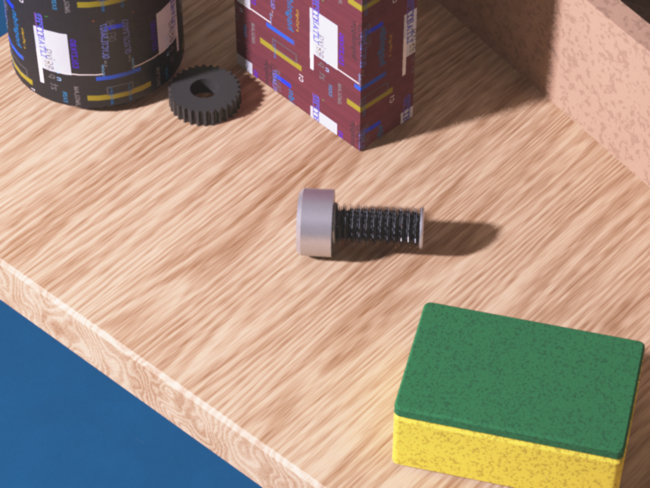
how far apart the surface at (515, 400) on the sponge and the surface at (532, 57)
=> 0.24 meters.
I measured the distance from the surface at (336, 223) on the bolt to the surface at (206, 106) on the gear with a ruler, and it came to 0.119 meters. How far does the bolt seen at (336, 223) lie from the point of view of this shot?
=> 1.004 meters.
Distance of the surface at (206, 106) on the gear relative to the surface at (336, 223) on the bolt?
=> 0.119 meters.
